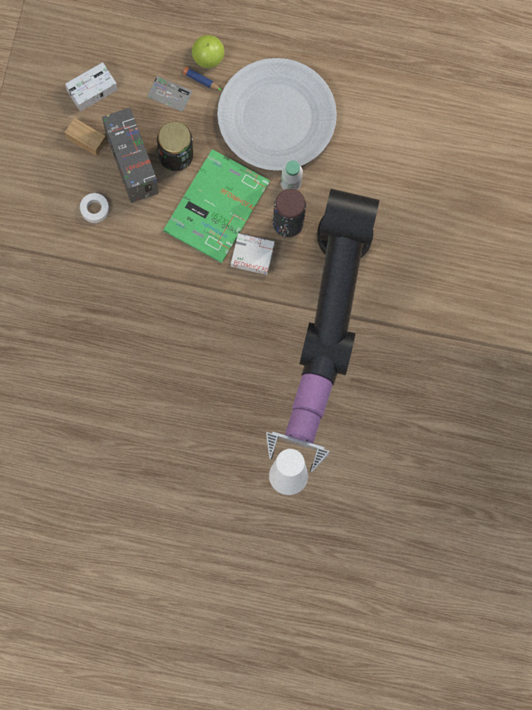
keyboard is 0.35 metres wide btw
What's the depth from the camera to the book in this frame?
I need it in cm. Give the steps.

Real span ≈ 21.1 cm
Opposite edges: (192, 246), (240, 164)
Span in the image = √((240 − 192)² + (246 − 164)²) = 95 px
Focal length ≈ 1580 px
Distance from the camera = focal length × real span / span in the image = 1580 × 21.1 / 95 = 350.9 cm
